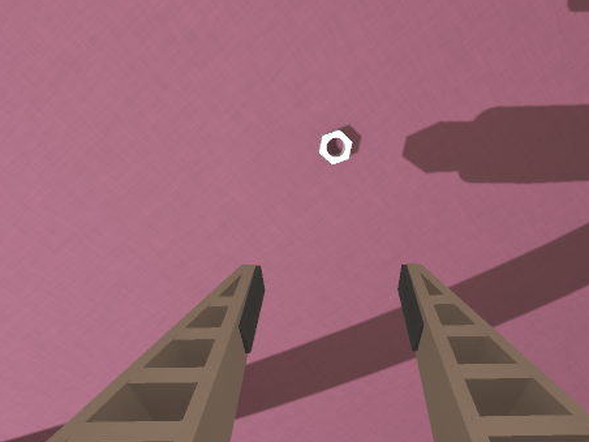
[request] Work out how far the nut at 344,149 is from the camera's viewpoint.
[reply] Roughly 20 centimeters from the viewpoint.
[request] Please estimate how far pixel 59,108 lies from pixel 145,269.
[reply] I get 11.2 centimeters.
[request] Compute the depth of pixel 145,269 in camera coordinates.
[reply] Its depth is about 24.2 centimeters.
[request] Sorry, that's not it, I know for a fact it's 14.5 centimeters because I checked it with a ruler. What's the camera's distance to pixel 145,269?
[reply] It's 14.5 centimeters.
